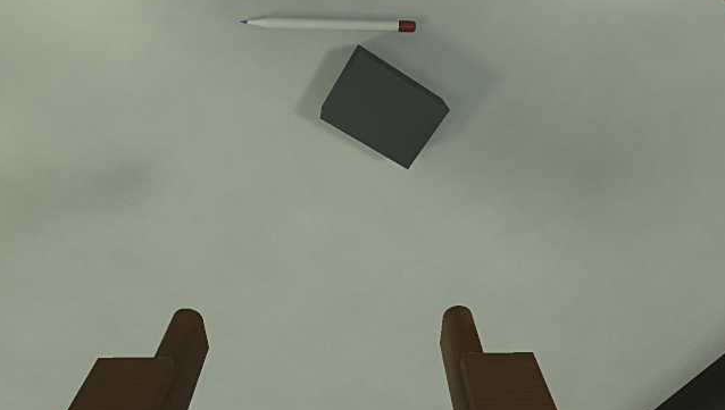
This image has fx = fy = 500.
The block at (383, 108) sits 33 cm from the camera.
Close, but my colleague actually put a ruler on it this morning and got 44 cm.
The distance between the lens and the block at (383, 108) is 44 cm.
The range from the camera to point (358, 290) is 57 cm.
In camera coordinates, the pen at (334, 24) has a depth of 44 cm.
